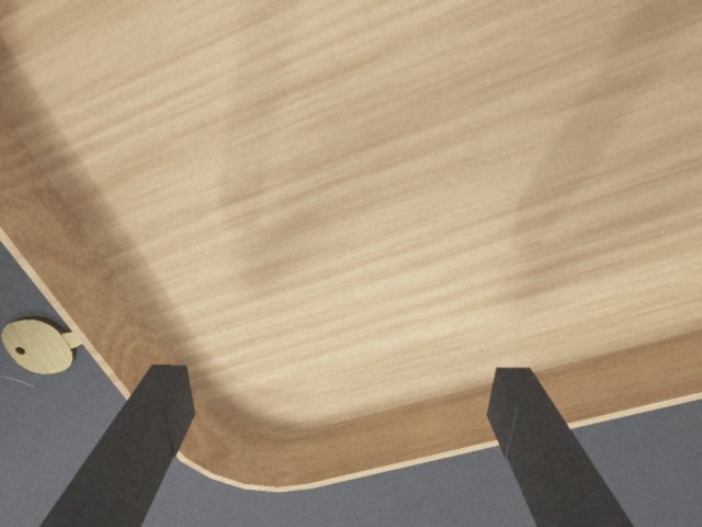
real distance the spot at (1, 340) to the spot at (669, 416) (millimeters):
286
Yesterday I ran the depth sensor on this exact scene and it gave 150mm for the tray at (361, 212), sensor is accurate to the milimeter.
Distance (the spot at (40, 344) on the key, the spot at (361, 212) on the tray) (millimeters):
155
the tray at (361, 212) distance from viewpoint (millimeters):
150
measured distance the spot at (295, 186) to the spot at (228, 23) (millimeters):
54
